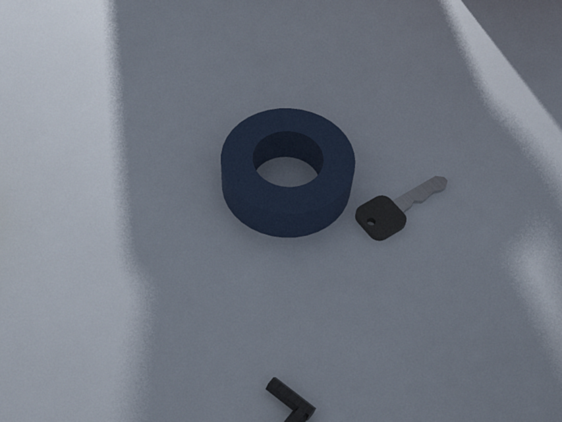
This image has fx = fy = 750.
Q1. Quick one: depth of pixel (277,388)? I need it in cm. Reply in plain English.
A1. Somewhere near 28.9 cm.

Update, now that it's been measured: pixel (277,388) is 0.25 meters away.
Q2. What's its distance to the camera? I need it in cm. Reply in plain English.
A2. No need to estimate: it's 25 cm.

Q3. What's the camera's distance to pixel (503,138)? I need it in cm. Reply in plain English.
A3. The camera is 32.3 cm from pixel (503,138).

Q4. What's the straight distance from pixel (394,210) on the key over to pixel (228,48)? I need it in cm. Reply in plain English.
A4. I get 11.5 cm.

